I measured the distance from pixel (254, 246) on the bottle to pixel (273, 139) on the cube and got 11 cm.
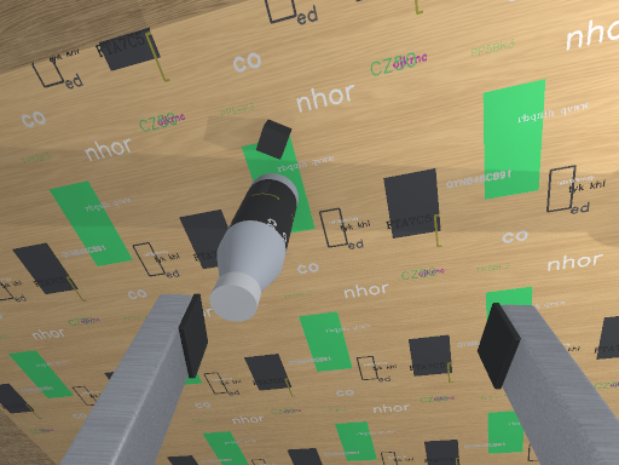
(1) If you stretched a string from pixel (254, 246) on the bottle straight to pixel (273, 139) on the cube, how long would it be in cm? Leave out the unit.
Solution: 11
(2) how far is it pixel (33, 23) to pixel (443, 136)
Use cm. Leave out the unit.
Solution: 120.7
